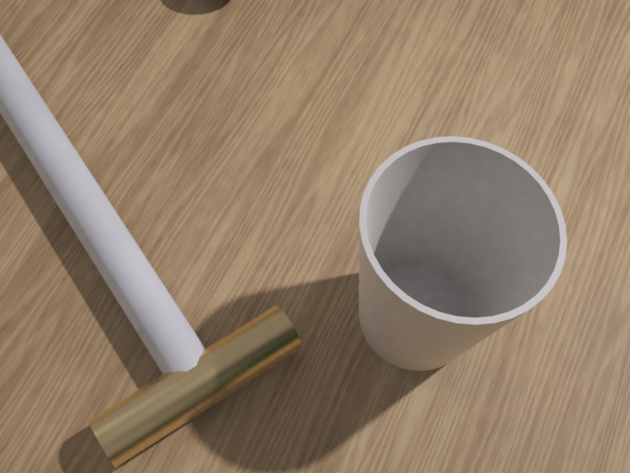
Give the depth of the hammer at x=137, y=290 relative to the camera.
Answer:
approximately 16.2 inches
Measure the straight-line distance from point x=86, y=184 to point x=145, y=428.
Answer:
approximately 5.5 inches
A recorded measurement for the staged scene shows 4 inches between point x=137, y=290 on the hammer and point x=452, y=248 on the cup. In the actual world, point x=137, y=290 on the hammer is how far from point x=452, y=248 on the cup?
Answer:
4 inches
